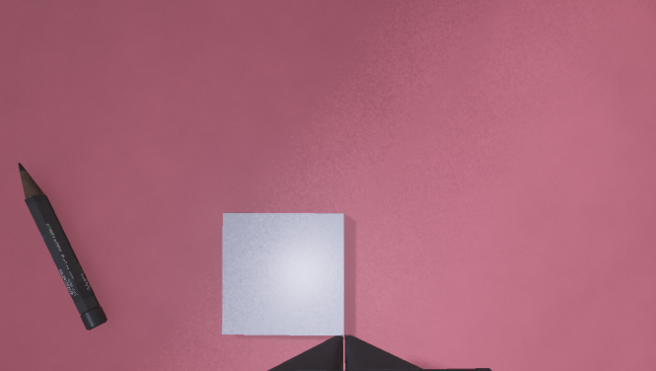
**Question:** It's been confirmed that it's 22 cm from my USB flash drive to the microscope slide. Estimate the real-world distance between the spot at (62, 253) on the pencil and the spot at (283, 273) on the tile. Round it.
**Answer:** about 13 cm

